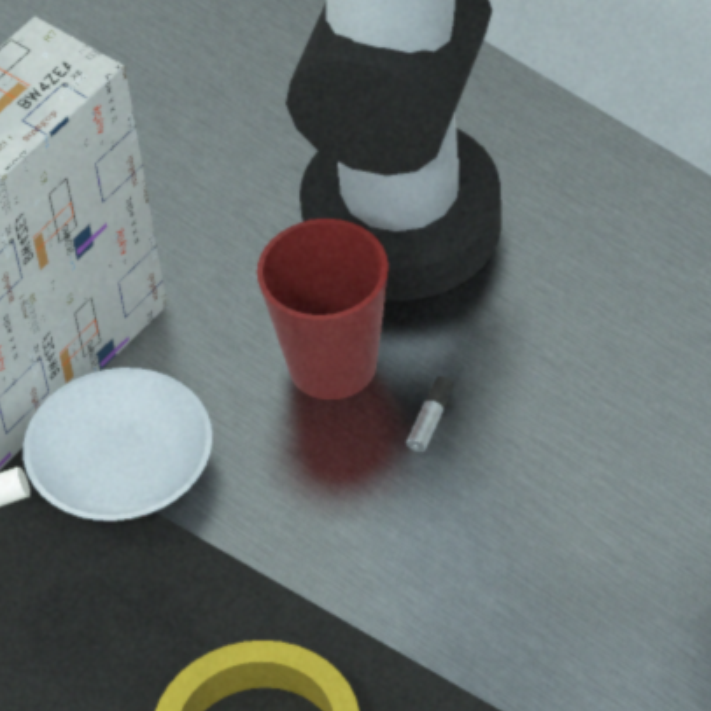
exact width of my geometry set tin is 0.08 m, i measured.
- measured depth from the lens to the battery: 1.55 m
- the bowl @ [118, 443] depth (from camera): 1.55 m
